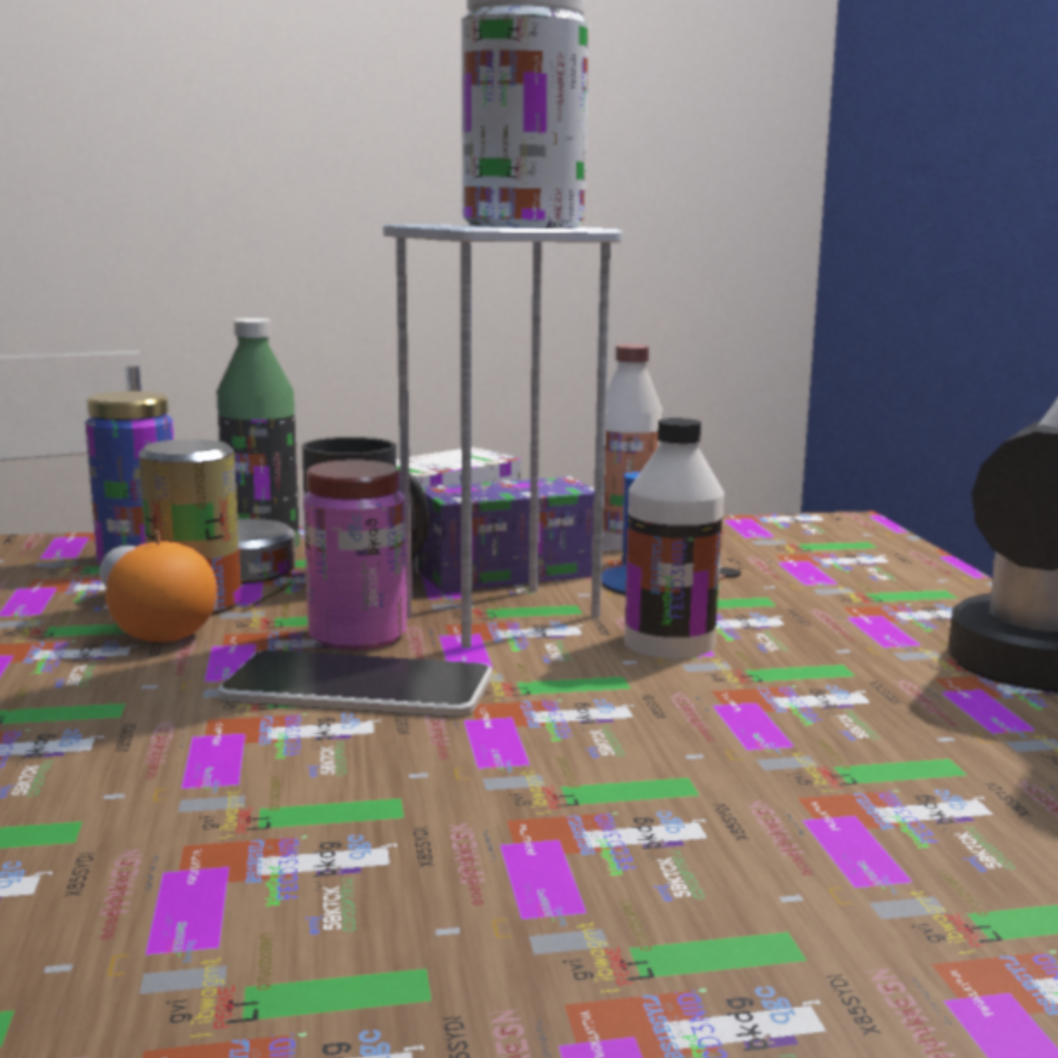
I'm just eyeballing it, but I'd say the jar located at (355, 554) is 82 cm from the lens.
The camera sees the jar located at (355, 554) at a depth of 86 cm.
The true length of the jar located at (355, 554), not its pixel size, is 13 cm.
